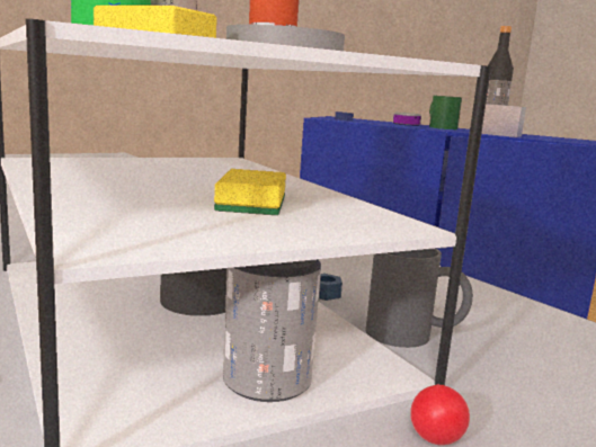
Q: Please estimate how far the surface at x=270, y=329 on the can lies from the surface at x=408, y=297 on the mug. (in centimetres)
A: 19.2
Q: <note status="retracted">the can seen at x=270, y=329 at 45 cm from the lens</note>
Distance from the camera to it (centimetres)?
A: 44.2
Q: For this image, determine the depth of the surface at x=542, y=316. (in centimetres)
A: 70.8
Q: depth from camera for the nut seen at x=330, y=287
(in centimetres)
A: 70.9
